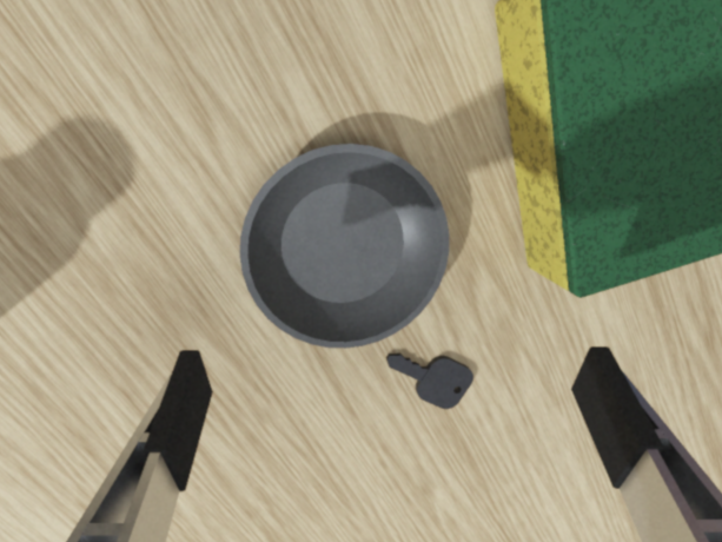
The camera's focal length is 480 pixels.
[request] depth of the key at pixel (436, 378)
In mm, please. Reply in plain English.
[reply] The z-distance from the camera to the key at pixel (436, 378) is 227 mm.
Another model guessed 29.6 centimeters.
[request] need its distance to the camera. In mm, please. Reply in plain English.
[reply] The distance from the camera to the key at pixel (436, 378) is 227 mm.
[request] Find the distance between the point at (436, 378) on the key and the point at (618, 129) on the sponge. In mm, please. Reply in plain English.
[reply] Measured point to point, the point at (436, 378) on the key and the point at (618, 129) on the sponge are 129 mm apart.
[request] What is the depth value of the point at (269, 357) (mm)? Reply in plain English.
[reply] Measured from the camera, the point at (269, 357) is 212 mm away.
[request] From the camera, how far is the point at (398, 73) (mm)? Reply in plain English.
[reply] Relative to the camera, the point at (398, 73) sits at a depth of 184 mm.
